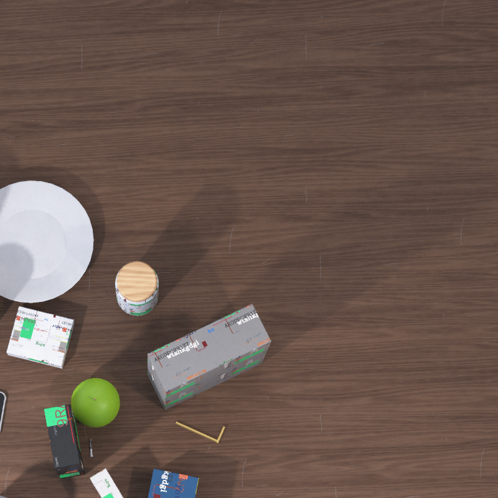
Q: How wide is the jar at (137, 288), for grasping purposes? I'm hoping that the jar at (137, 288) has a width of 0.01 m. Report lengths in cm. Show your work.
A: Distance: about 245.6 cm
Endpoints: (116, 288), (158, 288)
Size in the image = 158 - 116 = 42 px
Focal length: about 1650 px
True size = distance * size in the image / focal length = 245.6 * 42 / 1650 = 6.3 cm
